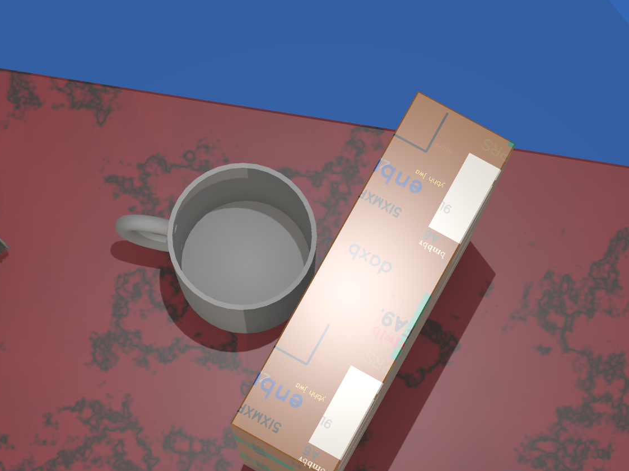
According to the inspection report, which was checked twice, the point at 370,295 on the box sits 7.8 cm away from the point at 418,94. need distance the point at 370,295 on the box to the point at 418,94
7.8 cm
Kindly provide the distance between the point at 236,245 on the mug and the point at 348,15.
54.3 cm
